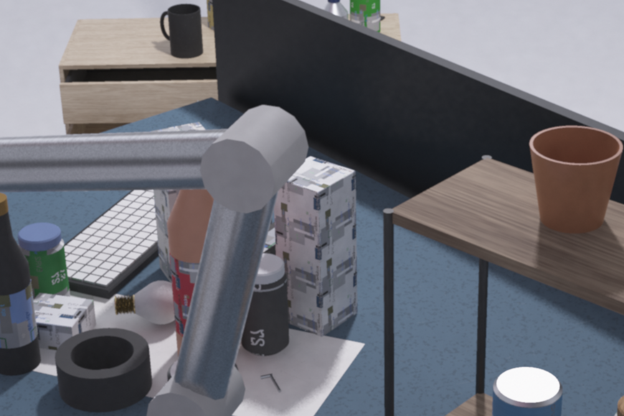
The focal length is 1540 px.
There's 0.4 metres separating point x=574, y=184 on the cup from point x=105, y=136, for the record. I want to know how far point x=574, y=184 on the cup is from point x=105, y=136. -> 0.4 metres
